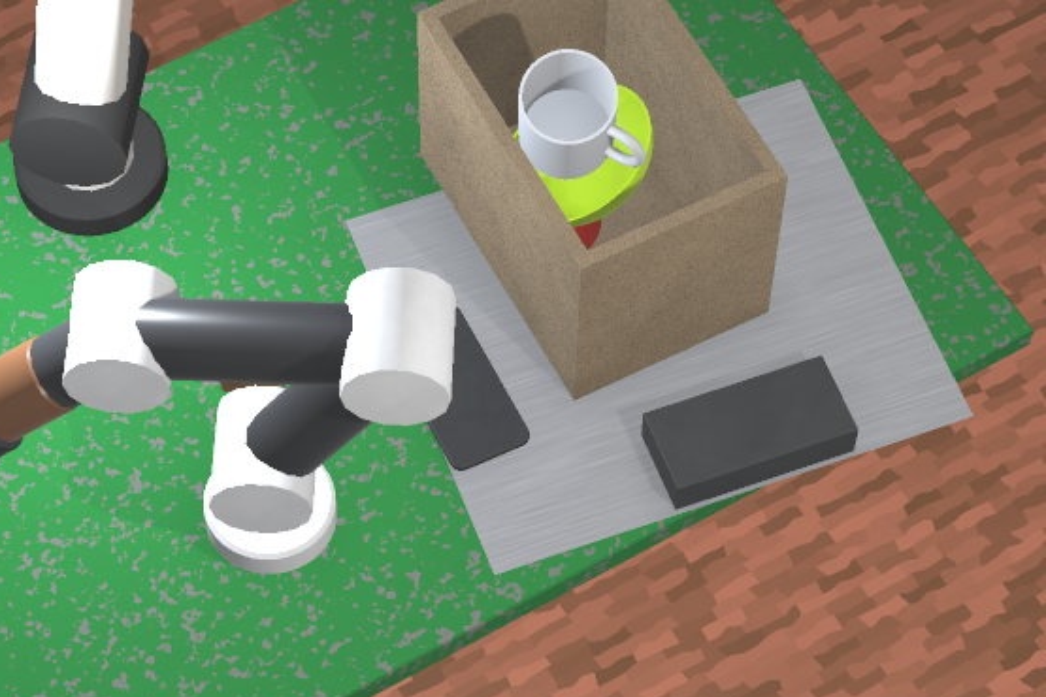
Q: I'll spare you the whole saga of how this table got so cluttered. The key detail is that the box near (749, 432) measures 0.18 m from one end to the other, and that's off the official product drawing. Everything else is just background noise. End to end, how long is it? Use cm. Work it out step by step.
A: Actual size = 18.0 cm (your figure)
There's nothing to calculate: the length is 18.0 cm.
